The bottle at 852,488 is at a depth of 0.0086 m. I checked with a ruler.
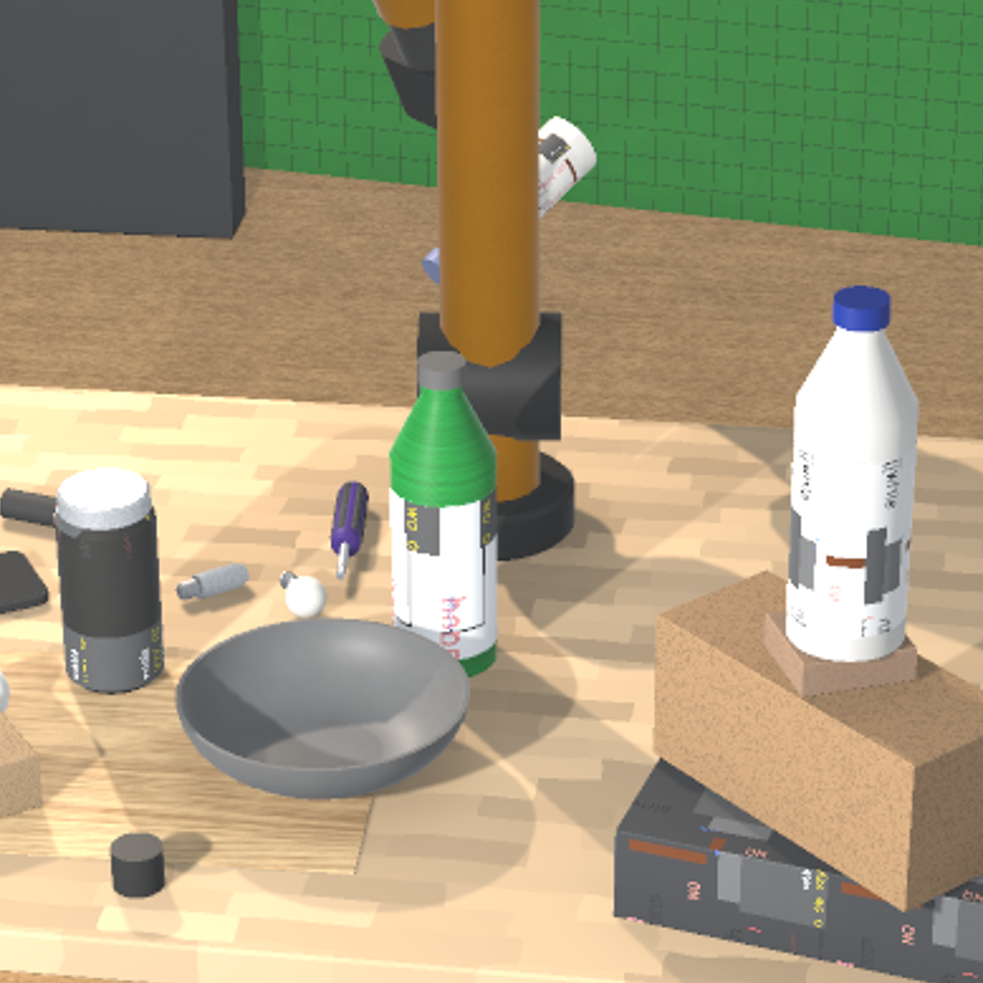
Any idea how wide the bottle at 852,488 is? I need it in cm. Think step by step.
0.0086 m can't be right, so I'll go by the picture.
Depth ≈ 180.6 cm
Edge pixels: (794, 470), (913, 477)
Span in pixels = √((913 - 794)² + (477 - 470)²) = 119 px
Focal length ≈ 3400 px
Actual span = depth × span in pixels / focal length = 180.6 × 119 / 3400 = 6.3 cm
